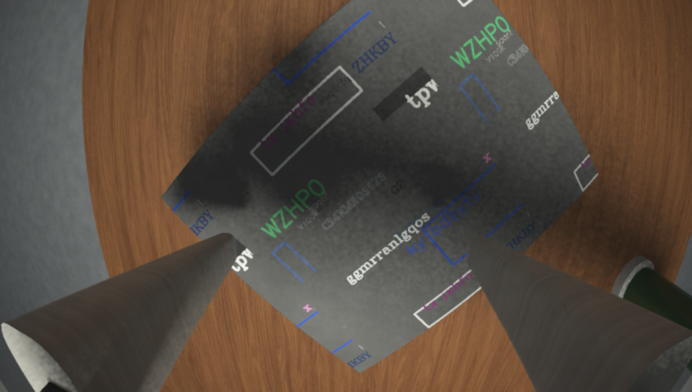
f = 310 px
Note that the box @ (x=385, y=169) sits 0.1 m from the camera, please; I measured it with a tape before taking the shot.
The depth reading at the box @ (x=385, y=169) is 0.1 m.
